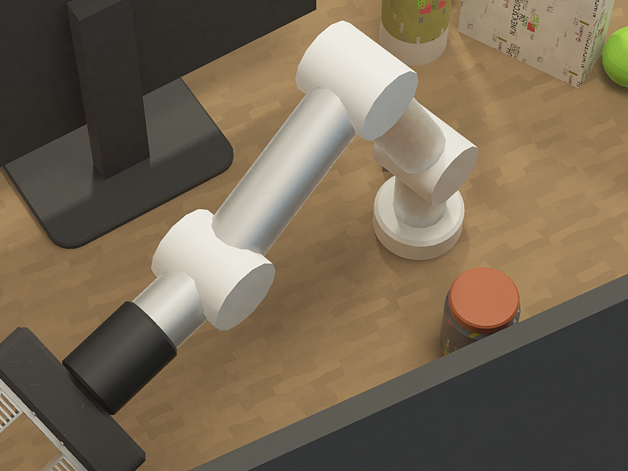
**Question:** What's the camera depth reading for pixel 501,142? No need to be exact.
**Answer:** 1.9 m.

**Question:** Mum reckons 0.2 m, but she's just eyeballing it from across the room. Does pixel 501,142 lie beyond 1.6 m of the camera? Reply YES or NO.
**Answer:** YES.

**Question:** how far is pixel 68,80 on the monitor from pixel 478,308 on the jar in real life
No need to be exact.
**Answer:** 0.5 m.

